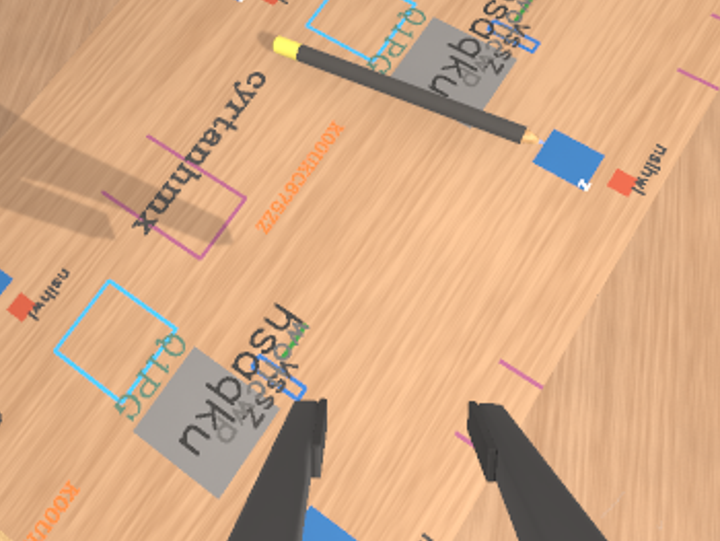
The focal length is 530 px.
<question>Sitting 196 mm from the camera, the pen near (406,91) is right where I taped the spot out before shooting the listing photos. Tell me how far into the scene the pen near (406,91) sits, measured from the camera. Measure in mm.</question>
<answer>196 mm</answer>
